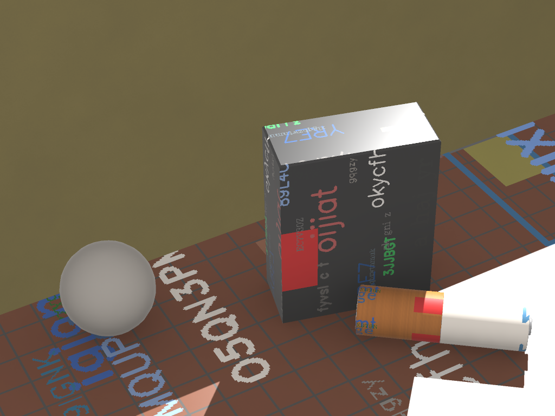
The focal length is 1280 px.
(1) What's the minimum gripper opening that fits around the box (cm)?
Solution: 7.2 cm
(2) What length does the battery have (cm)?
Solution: 7 cm
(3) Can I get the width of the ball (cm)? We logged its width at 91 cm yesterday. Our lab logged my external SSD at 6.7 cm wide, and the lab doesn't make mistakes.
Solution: 91 cm can't be right. It looks like about 3.9 cm.
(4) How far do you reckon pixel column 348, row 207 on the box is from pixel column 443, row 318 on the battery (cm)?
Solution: 6 cm
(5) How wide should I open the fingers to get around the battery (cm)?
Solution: 2.1 cm
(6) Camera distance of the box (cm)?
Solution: 51.1 cm
